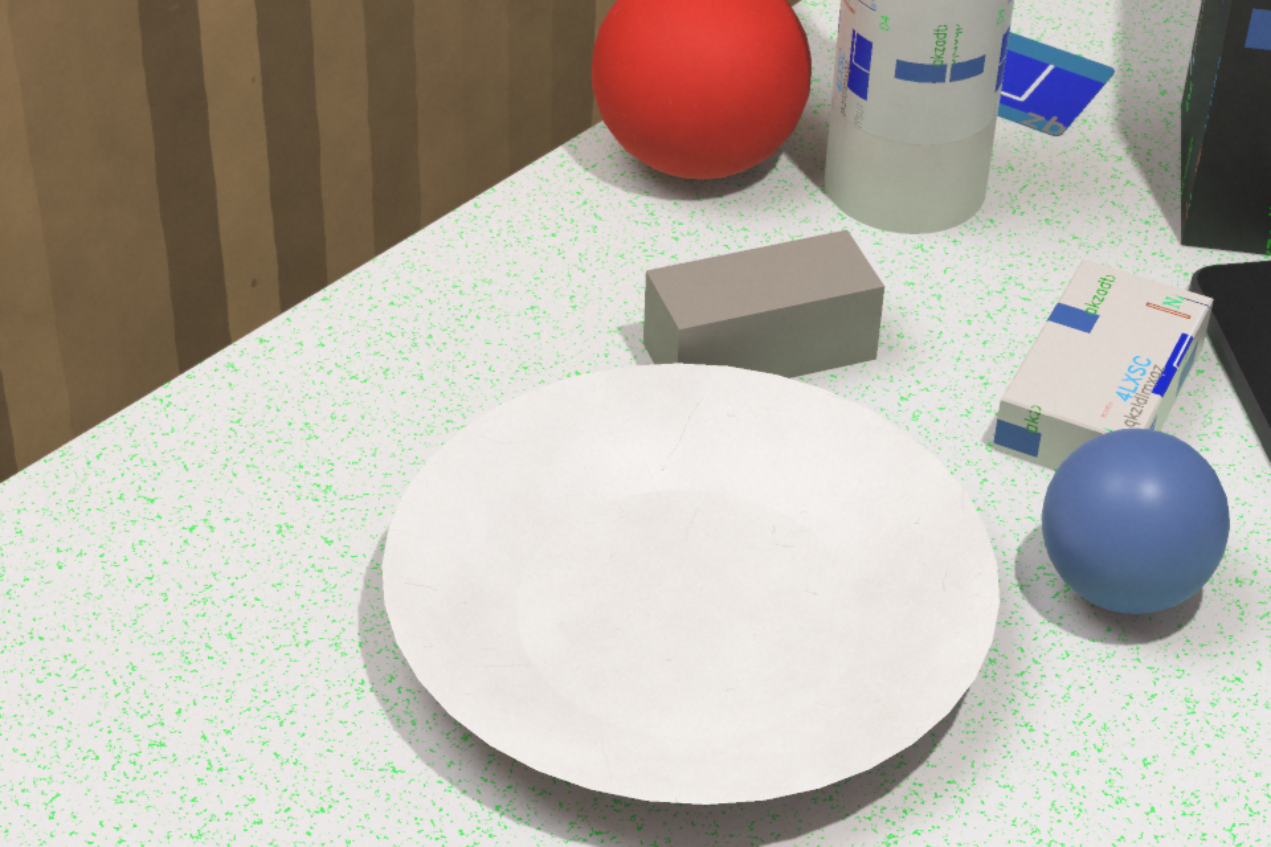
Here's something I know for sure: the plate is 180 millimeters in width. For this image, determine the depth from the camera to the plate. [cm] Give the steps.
Real span = 18.0 cm (from the question)
Edge pixels: (383, 584), (997, 584)
Span in the image = 997 - 383 = 614 px
Focal length ≈ 2660 px
Distance from the camera = focal length * real span / span in the image = 2660 * 18.0 / 614 = 78.0 cm
